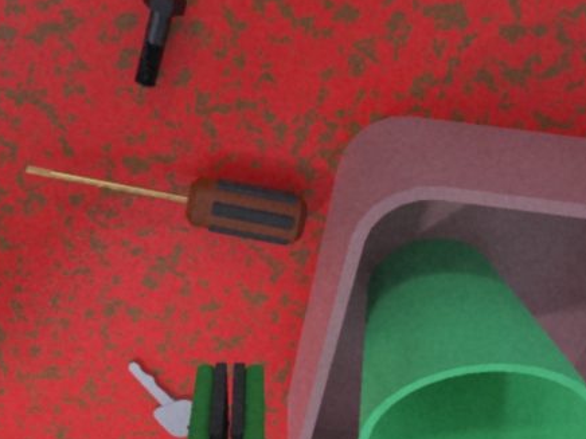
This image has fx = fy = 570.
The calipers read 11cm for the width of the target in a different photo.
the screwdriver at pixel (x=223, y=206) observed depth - 21cm
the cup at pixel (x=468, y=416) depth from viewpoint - 23cm
